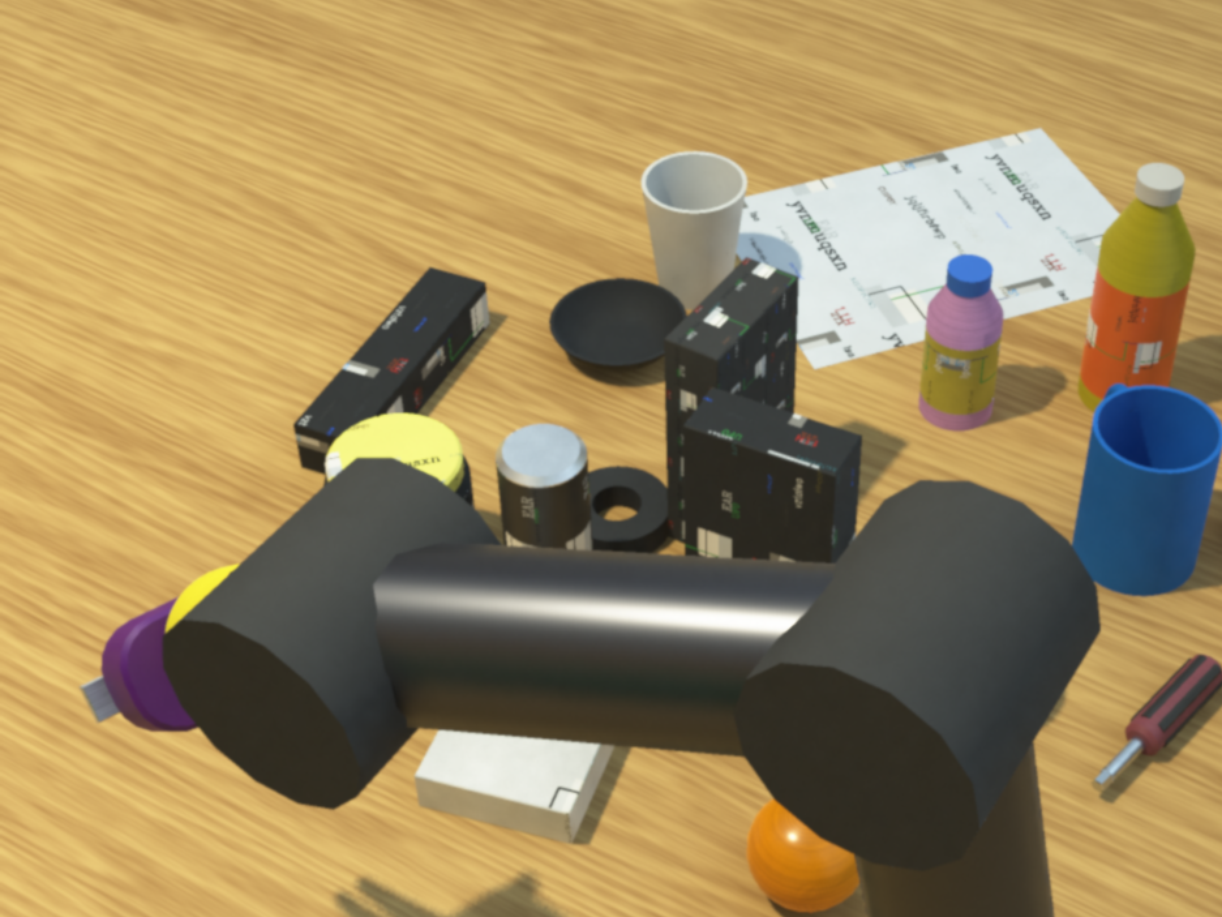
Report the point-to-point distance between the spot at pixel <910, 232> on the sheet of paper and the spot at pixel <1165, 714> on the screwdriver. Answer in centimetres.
51.1
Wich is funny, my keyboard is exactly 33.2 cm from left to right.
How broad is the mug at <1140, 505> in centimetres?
7.8
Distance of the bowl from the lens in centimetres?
146.8
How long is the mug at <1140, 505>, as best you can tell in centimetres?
13.2
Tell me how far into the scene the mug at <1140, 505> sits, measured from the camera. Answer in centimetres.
123.3
